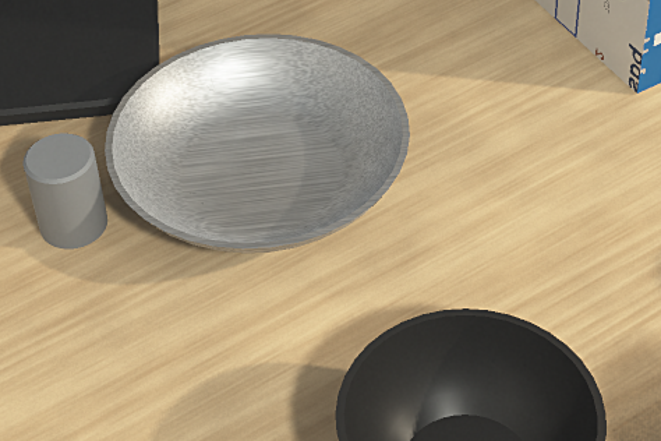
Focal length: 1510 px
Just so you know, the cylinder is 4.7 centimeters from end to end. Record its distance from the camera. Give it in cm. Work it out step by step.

Real span ≈ 4.7 cm (as stated)
Edge pixels: (53, 136), (80, 245)
Span in pixels = √((80 − 53)² + (245 − 136)²) = 112 px
Depth = focal length × real span / span in pixels = 1510 × 4.7 / 112 = 63.4 cm
